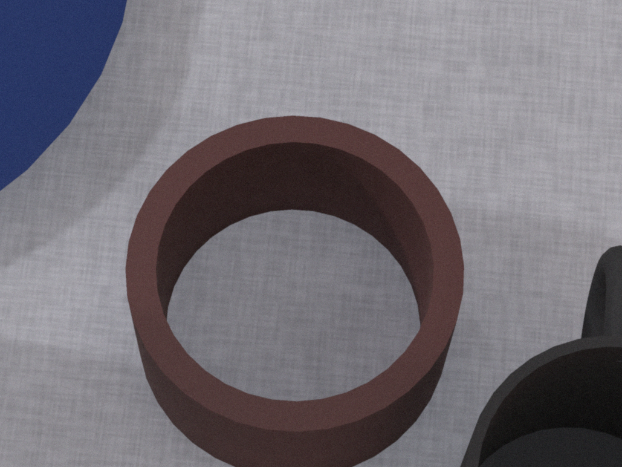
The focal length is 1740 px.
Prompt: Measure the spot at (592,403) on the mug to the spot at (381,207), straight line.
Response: About 83 millimeters

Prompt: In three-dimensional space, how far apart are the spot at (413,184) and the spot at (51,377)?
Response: About 122 millimeters

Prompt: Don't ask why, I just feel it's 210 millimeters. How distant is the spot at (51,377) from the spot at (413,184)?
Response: About 122 millimeters

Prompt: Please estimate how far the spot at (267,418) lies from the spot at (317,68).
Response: About 139 millimeters

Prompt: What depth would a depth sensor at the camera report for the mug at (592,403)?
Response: About 482 millimeters

